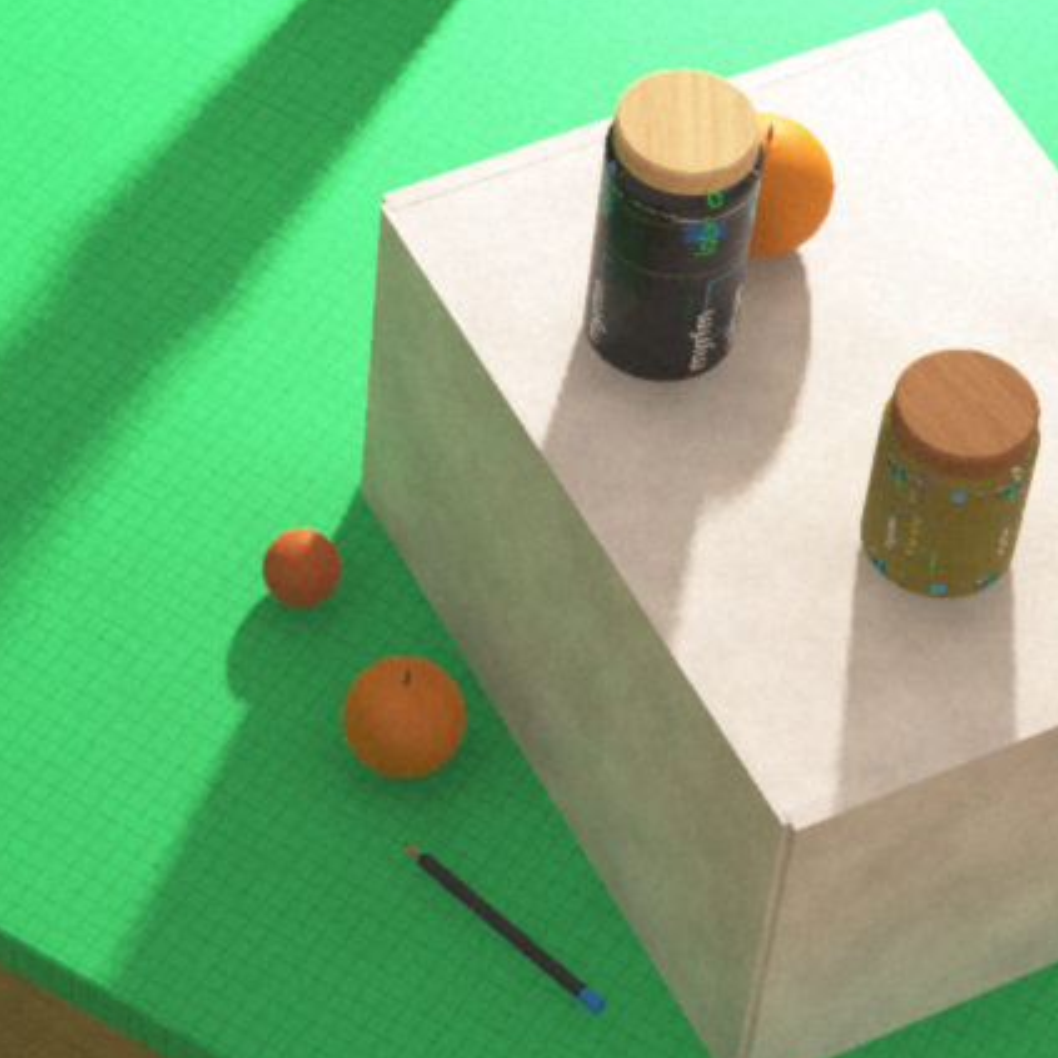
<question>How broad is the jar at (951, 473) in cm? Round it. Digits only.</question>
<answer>7</answer>
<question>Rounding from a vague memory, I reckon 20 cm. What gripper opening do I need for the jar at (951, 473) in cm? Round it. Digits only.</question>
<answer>7</answer>
